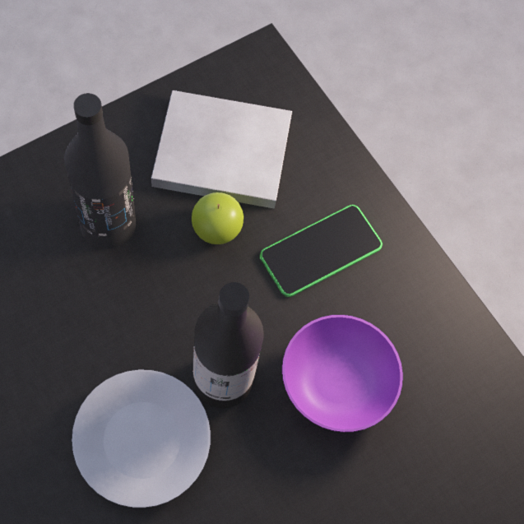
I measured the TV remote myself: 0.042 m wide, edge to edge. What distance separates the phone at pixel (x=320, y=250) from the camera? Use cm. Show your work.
Real size ~ 7.5 cm
Endpoints: (308, 226), (333, 274)
Size in the image = sqrt((333 - 308)**2 + (274 - 226)**2) = 54 px
Focal length ~ 950 px
Depth = focal length * real size / size in the image = 950 * 7.5 / 54 = 131.9 cm
